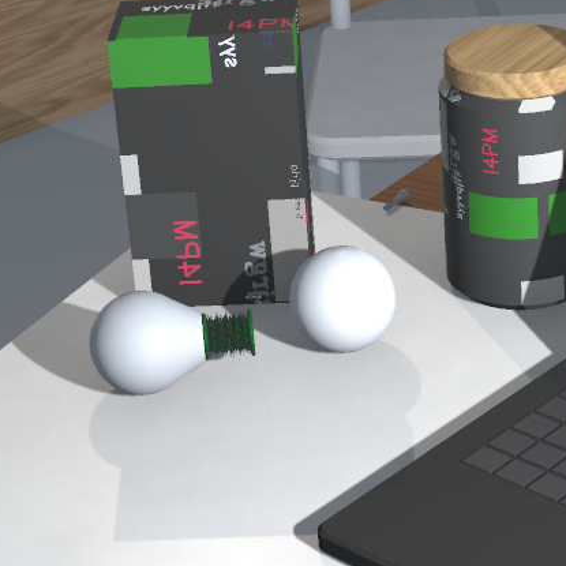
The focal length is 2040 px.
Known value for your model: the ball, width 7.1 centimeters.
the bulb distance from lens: 132 centimeters
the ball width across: 7.1 centimeters
